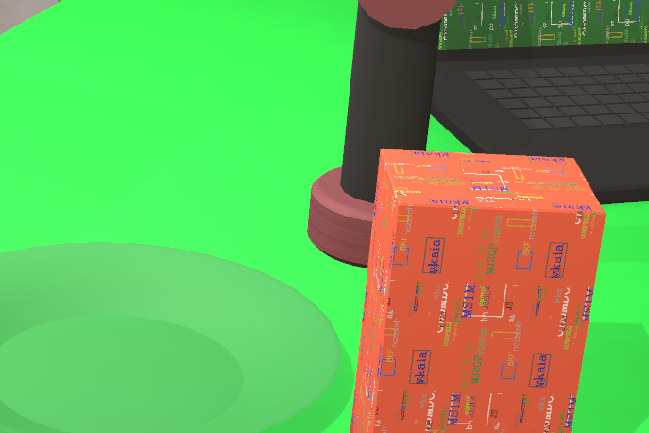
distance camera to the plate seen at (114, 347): 98.6 centimeters
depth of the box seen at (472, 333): 83.7 centimeters
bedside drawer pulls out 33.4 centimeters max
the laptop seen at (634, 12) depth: 146.3 centimeters
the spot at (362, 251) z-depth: 110 centimeters
